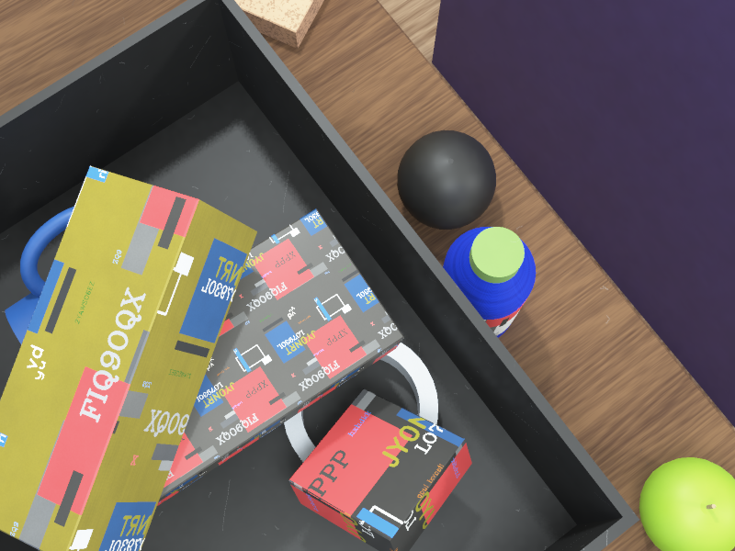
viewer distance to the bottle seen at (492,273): 56.6 cm
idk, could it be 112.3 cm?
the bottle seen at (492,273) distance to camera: 56.6 cm
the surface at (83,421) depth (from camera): 49.3 cm
